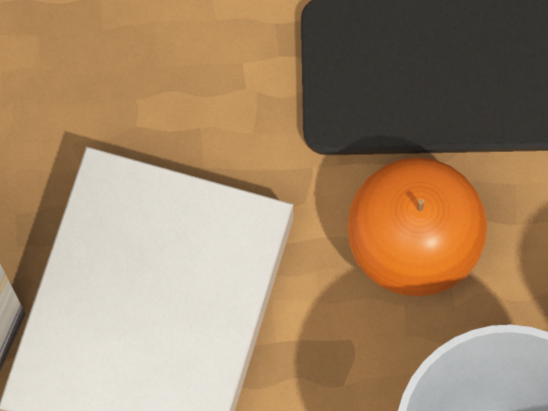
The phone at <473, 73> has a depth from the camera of 1015 mm.
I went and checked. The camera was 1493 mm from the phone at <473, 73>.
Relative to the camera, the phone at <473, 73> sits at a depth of 1493 mm.
